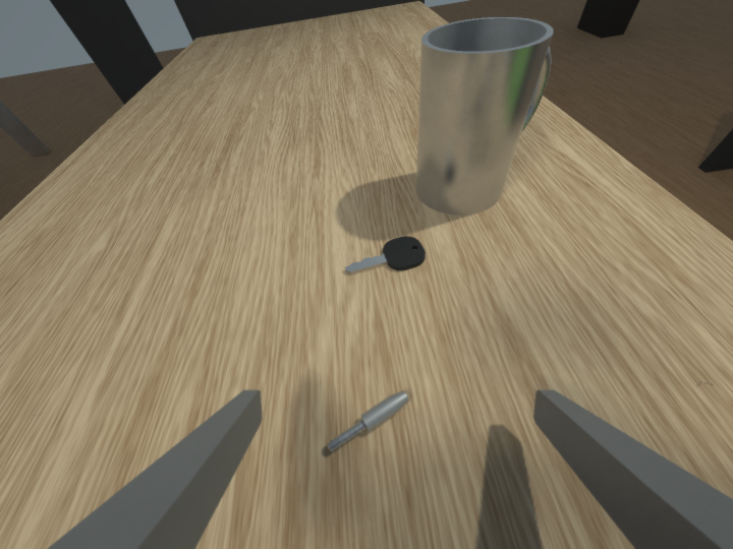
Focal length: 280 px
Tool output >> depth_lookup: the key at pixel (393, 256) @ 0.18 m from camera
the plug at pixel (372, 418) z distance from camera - 0.12 m
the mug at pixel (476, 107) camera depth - 0.147 m
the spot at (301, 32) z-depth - 0.607 m
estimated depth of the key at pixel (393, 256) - 0.18 m
